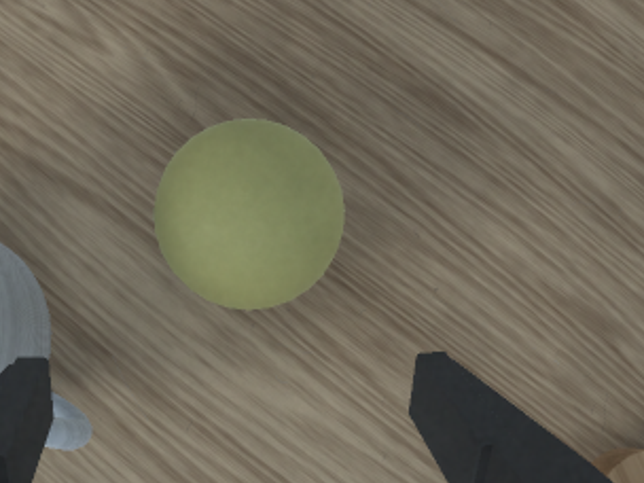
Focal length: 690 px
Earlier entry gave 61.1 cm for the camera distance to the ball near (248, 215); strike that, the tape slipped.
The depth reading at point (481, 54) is 29.7 cm.
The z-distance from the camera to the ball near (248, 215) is 20.6 cm.
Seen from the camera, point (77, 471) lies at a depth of 24.7 cm.
